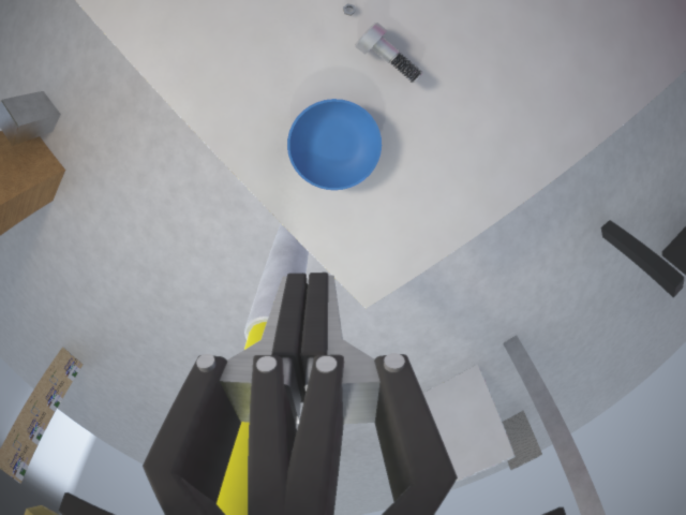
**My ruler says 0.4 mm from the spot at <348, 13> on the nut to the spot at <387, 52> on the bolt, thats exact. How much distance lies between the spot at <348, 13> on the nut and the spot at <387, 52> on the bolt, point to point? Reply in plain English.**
0.4 mm can't be right. It looks like about 67 mm.

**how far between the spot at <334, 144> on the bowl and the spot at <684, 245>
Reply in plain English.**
I get 2611 mm.

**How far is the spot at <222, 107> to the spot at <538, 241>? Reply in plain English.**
My estimate is 1477 mm.

